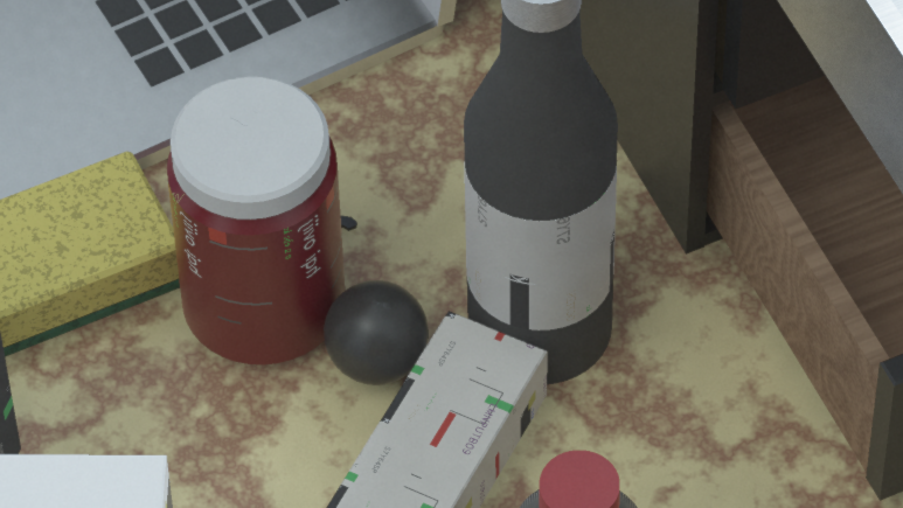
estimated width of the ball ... 0.04 metres
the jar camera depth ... 1.63 metres
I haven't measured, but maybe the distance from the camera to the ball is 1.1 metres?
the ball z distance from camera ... 1.67 metres
